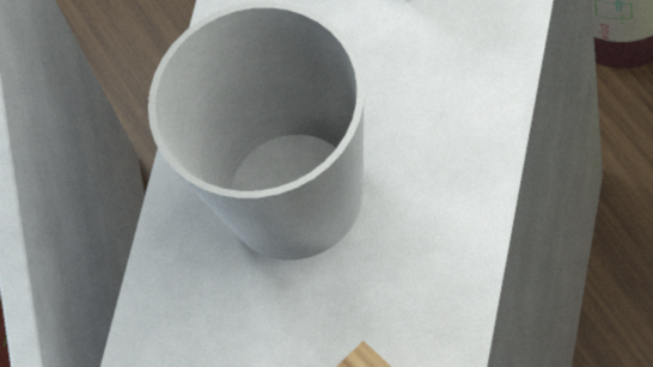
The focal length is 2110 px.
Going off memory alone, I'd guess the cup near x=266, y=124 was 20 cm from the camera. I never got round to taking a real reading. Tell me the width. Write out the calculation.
Depth: about 87.9 cm
Opposite edges: (150, 128), (362, 131)
Size in pixels = sqrt((362 - 150)^2 + (131 - 128)^2) = 212 px
True size = depth * size in pixels / focal length = 87.9 * 212 / 2110 = 8.8 cm
